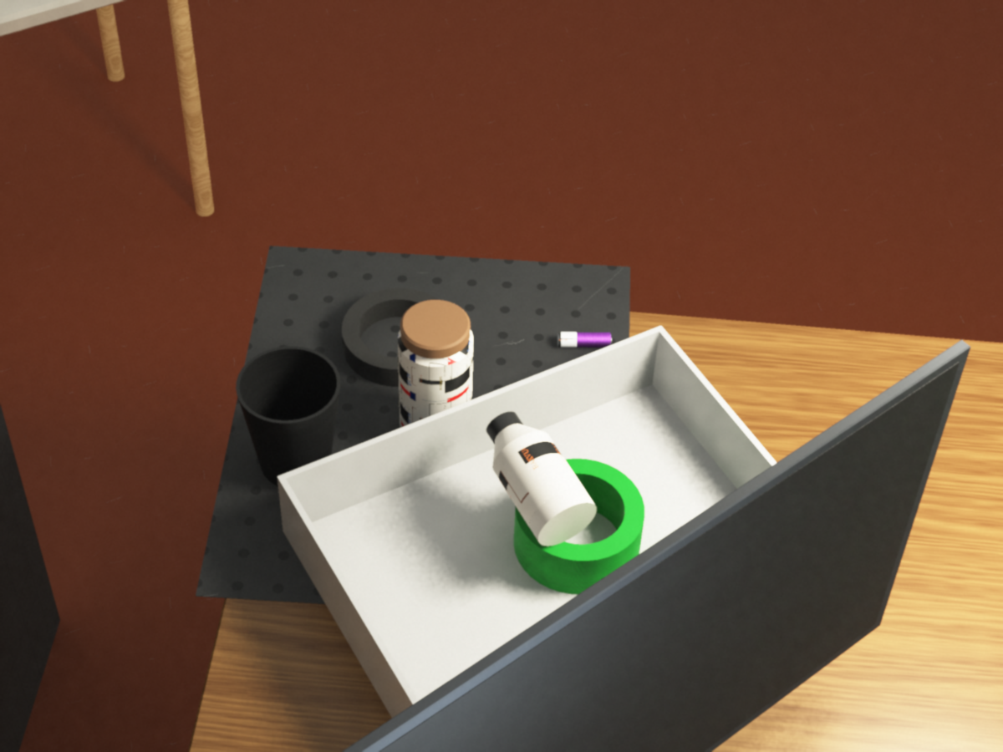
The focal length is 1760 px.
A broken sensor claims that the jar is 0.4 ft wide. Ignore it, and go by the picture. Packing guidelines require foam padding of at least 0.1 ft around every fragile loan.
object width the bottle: 0.2 ft.
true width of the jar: 0.2 ft.
